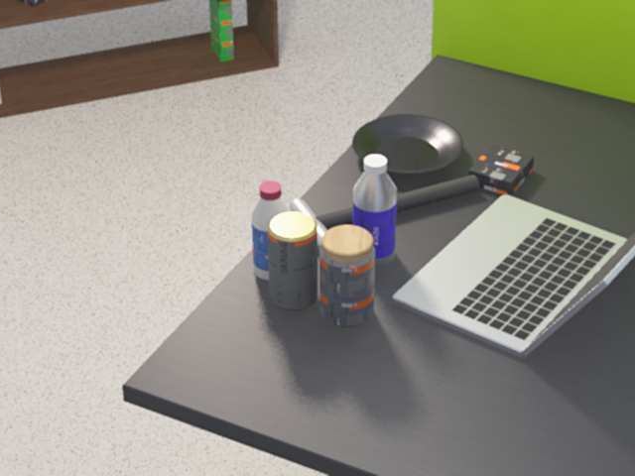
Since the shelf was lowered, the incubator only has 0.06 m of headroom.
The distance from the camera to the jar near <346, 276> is 2.05 m.
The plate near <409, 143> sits 2.47 m from the camera.
